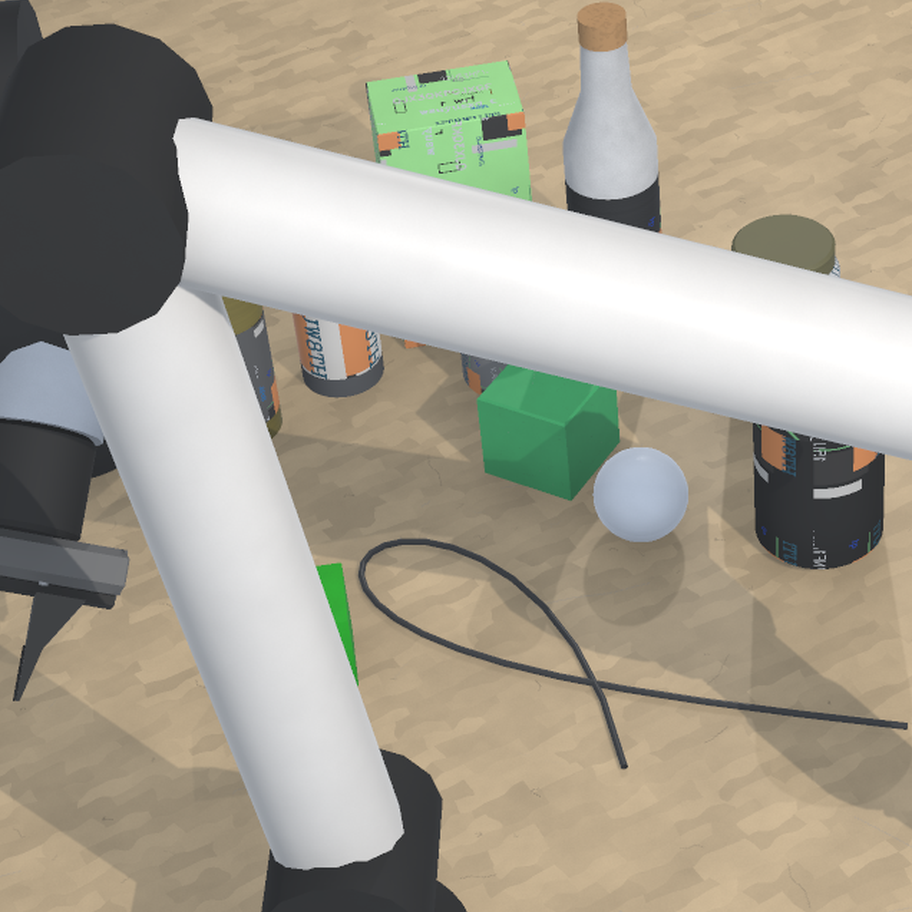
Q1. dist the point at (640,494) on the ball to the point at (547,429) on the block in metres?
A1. 0.08 metres.

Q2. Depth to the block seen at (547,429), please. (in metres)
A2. 1.53 metres.

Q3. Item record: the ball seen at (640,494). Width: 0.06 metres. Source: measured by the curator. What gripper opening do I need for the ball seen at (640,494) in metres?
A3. 0.06 metres.

